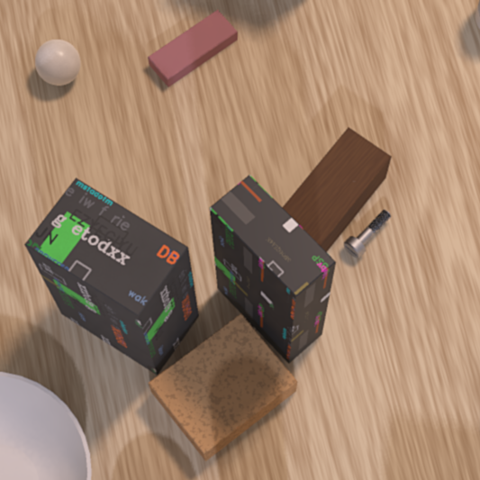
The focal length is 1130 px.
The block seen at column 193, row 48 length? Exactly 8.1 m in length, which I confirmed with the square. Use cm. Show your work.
8.1 m can't be right, so I'll go by the picture.
Distance ≈ 101.7 cm
Endpoints: (157, 72), (229, 23)
Apparent size = √((229 − 157)² + (72 − 23)²) = 87 px
Physical size = distance × apparent size ÷ focal length = 101.7 × 87 ÷ 1130 = 7.8 cm
